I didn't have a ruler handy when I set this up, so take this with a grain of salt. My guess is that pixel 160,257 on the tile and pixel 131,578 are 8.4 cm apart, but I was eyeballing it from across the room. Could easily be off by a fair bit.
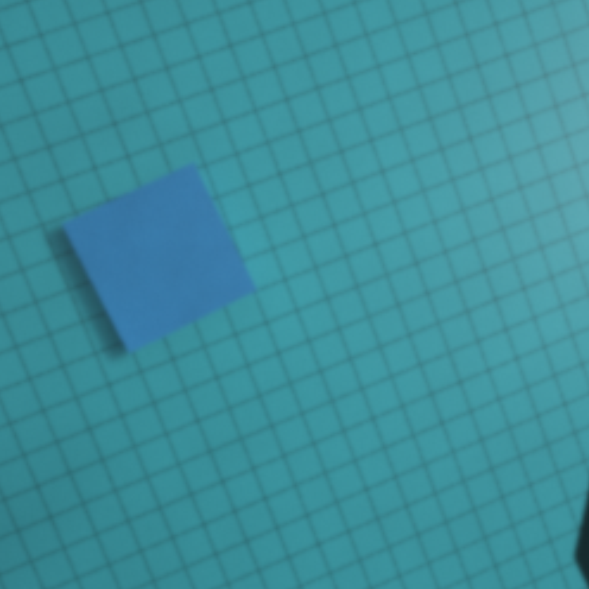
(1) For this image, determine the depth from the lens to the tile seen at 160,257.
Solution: Roughly 20.4 cm from the viewpoint.
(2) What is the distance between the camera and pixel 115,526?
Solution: It's roughly 20.6 cm from the lens.
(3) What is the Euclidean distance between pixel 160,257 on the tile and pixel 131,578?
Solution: Estimated: 10.5 cm.
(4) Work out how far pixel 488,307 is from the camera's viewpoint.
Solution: About 22.1 cm from the camera.
